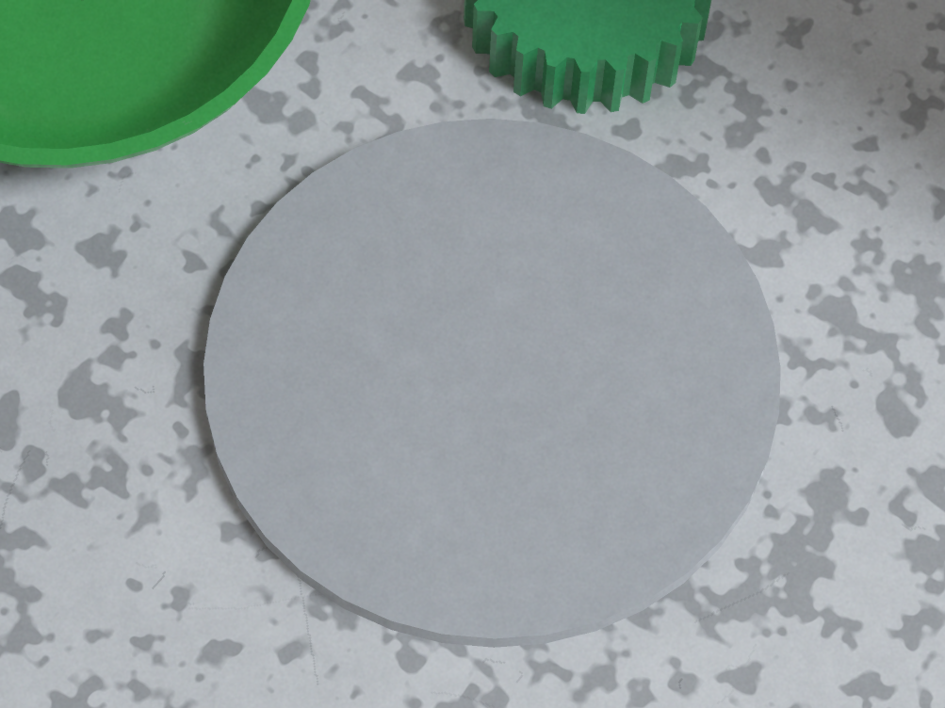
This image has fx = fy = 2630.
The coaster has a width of 9.3 cm.
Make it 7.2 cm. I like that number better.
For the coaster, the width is 9.3 cm.
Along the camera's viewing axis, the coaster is 42.6 cm out.
